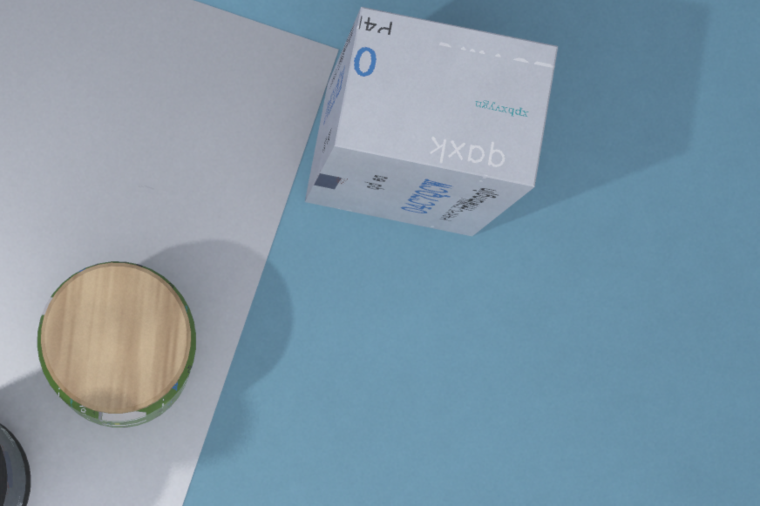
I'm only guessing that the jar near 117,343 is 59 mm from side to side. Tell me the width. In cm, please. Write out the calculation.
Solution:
Depth ≈ 80.5 cm
Endpoints: (60, 285), (176, 400)
Size in the image = √((176 - 60)² + (400 - 285)²) = 163 px
Focal length ≈ 1640 px
True size = depth · size in the image / focal length = 80.5 · 163 / 1640 = 8.0 cm
